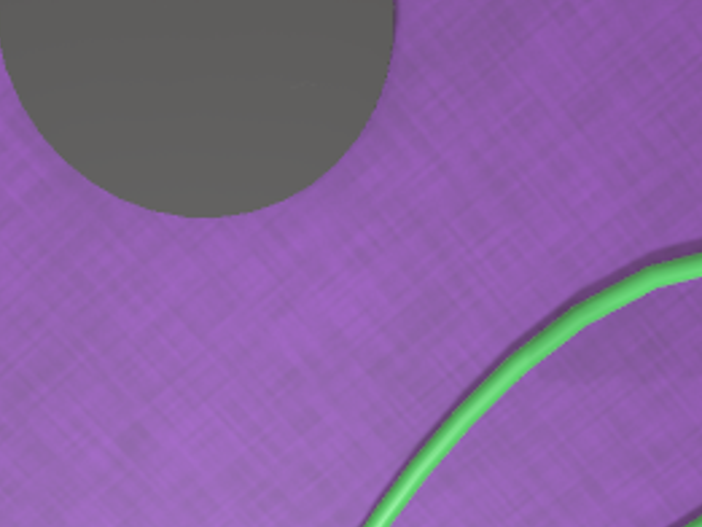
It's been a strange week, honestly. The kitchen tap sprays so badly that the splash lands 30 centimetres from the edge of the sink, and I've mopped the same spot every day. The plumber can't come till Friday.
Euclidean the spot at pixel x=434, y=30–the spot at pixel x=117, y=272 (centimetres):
9.9
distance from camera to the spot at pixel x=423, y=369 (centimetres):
28.6
